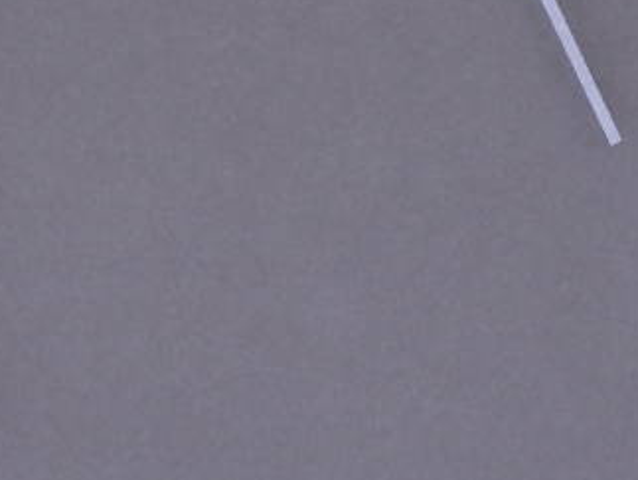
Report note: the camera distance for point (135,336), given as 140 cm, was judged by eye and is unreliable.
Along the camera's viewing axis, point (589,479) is 30.5 cm out.
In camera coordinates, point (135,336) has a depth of 27.9 cm.
